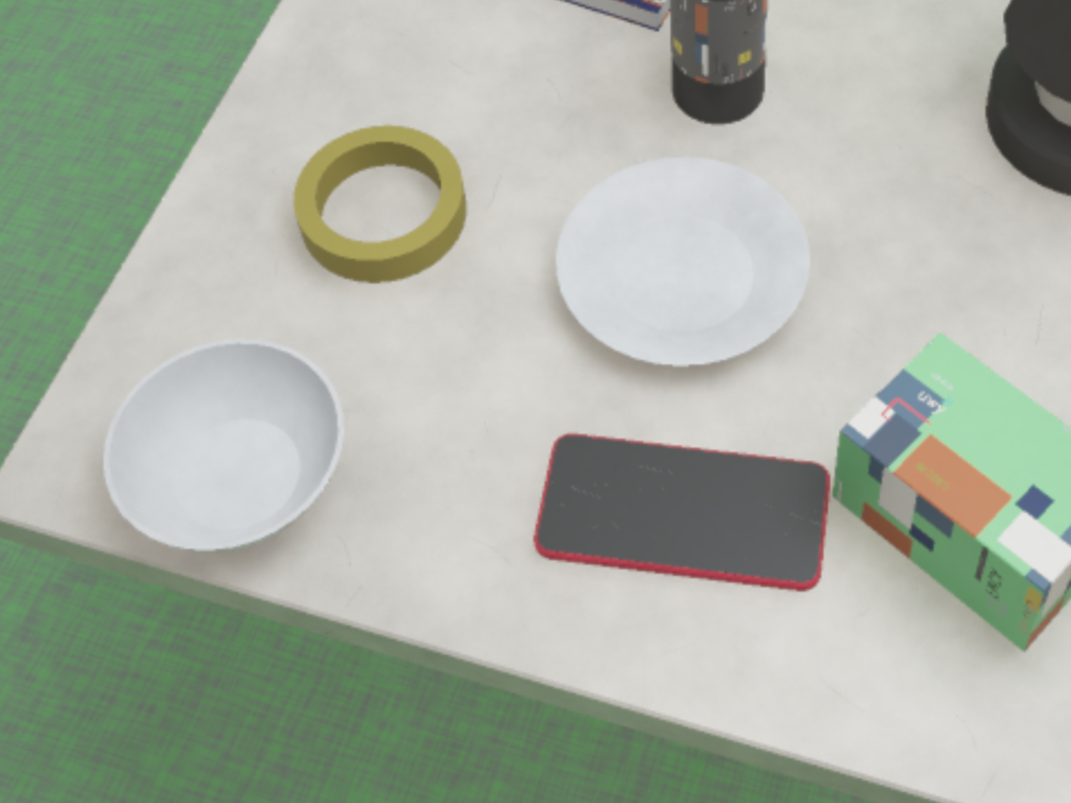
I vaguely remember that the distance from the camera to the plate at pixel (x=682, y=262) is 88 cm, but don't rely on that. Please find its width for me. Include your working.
Depth ≈ 107.4 cm
Opposite edges: (556, 260), (808, 260)
Apparent span = 808 − 556 = 252 px
Focal length ≈ 1830 px
True span = depth × apparent span / focal length = 107.4 × 252 / 1830 = 14.8 cm
